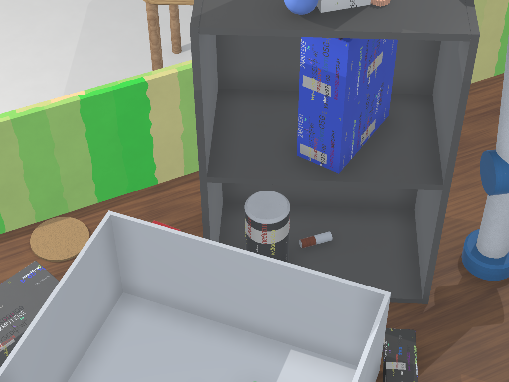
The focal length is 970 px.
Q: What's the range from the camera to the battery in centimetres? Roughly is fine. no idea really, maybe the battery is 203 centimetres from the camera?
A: 149 centimetres
